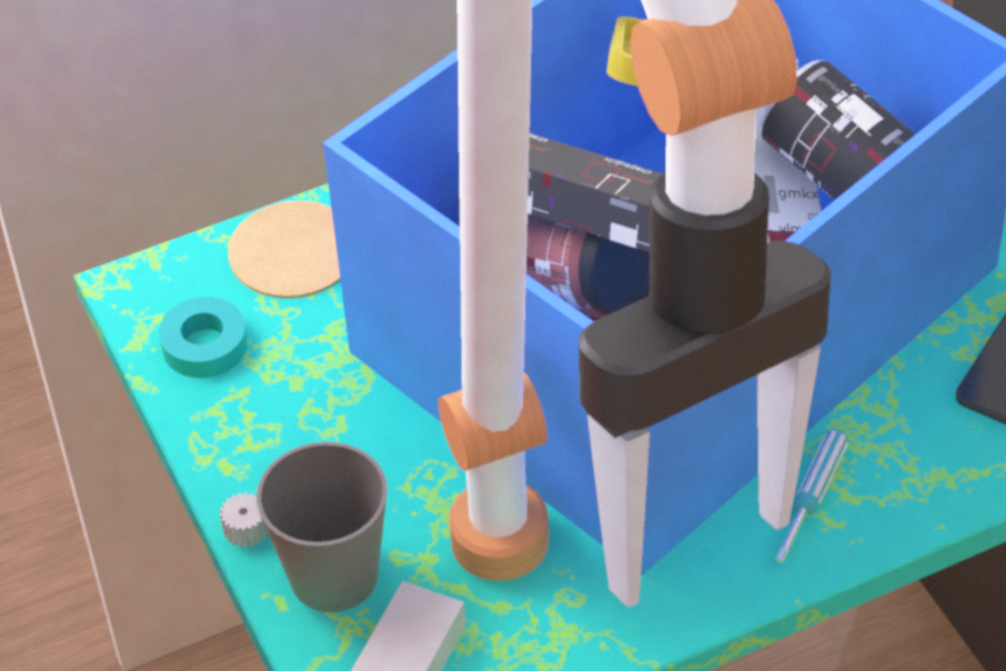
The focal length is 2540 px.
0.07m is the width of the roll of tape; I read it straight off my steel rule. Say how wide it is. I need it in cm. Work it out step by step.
Actual size ≈ 7.0 cm (given)
No estimate is needed, so the answer is 7.0 cm.
